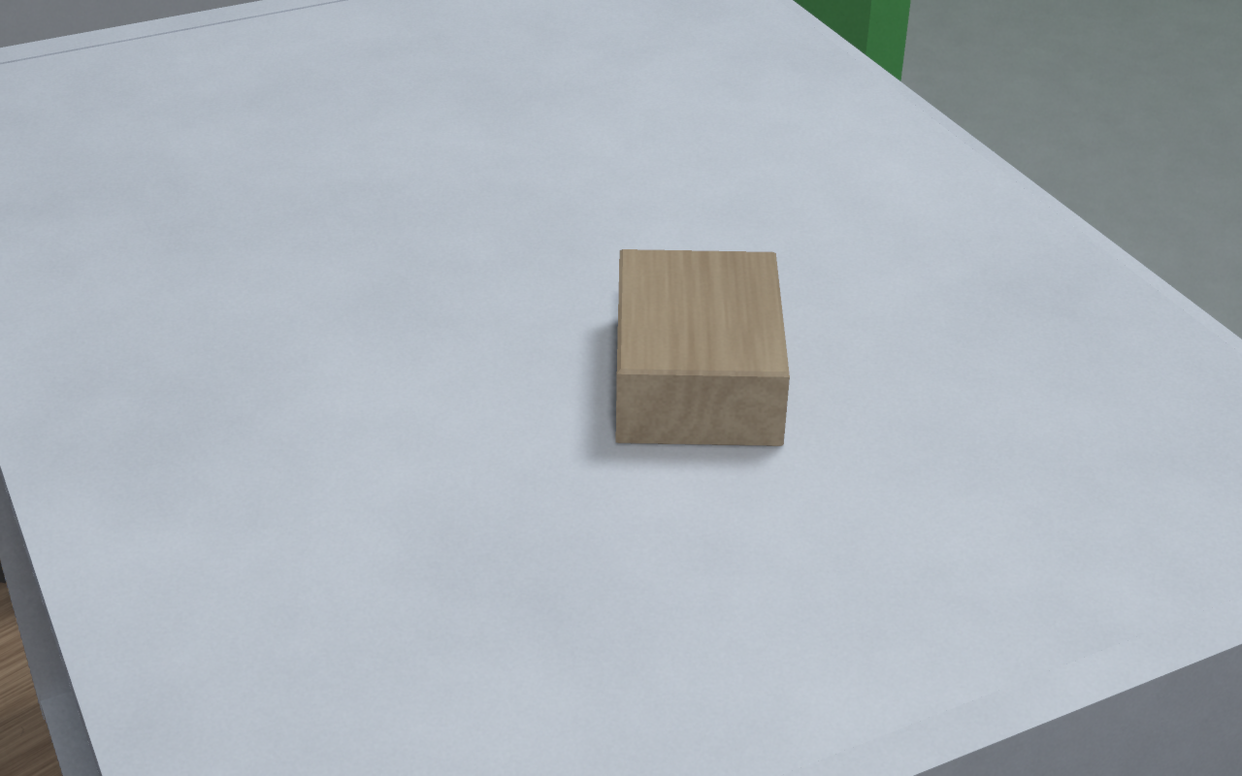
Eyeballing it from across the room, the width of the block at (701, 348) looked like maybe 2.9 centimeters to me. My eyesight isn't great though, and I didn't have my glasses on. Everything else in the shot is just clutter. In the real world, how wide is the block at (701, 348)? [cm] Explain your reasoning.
Distance from the camera ~ 34.7 cm
Endpoints: (617, 346), (786, 349)
Span in pixels = sqrt((786 - 617)**2 + (349 - 346)**2) = 169 px
Focal length ~ 1750 px
Real span = distance from the camera * span in pixels / focal length = 34.7 * 169 / 1750 = 3.4 cm
